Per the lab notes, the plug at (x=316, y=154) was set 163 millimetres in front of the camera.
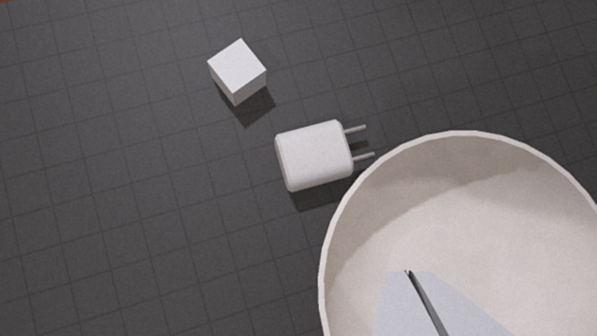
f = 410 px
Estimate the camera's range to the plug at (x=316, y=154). 163 millimetres
